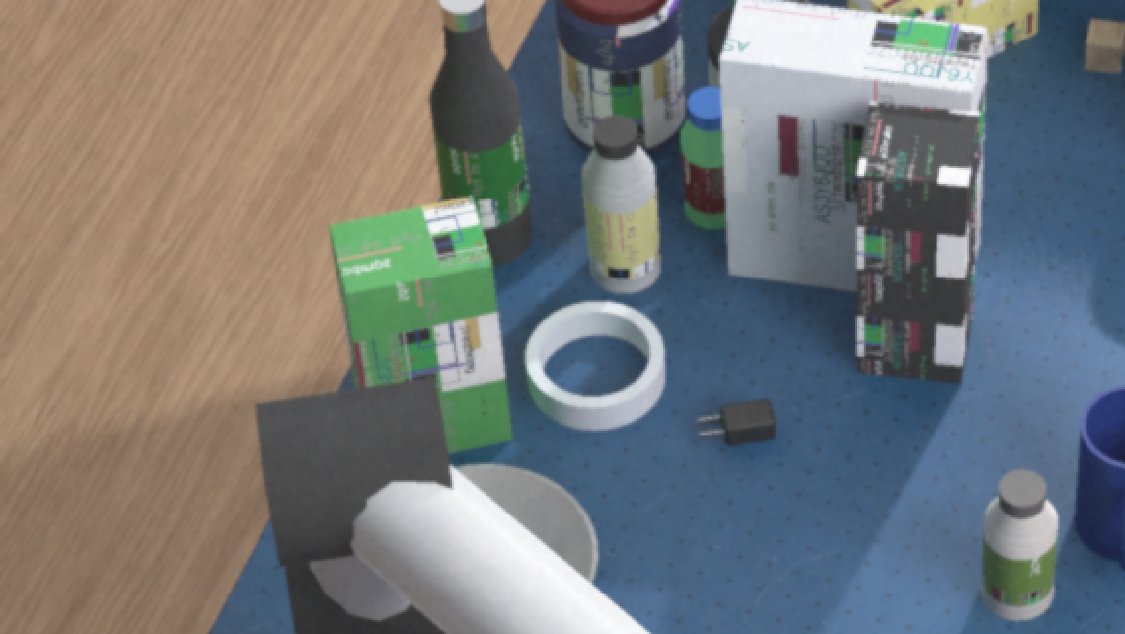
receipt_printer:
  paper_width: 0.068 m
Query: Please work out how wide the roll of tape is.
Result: 0.09 m.
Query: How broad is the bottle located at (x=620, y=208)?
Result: 0.05 m.
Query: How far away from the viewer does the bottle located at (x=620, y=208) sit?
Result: 2.6 m.
